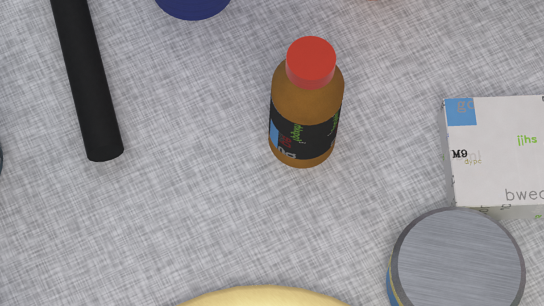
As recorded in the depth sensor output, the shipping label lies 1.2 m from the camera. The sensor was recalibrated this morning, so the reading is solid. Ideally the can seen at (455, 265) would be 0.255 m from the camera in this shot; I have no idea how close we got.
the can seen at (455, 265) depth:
0.809 m
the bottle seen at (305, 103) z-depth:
0.792 m
